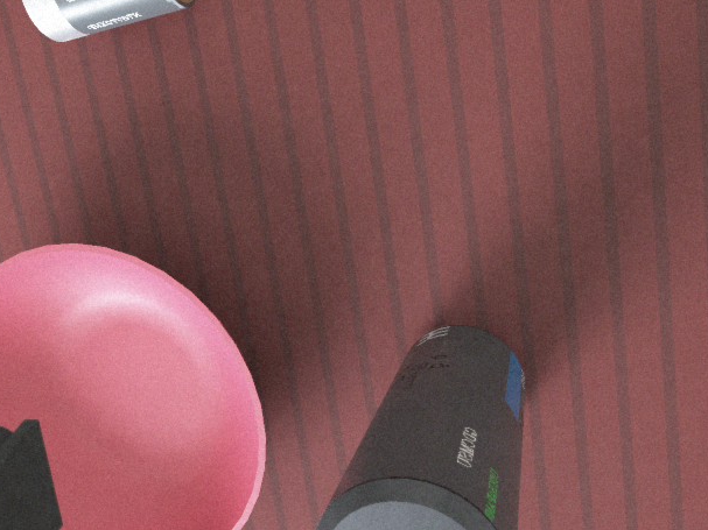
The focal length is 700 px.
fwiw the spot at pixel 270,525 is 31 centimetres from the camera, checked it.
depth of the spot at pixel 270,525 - 31 centimetres.
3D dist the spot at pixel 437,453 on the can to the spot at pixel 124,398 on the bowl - 19 centimetres.
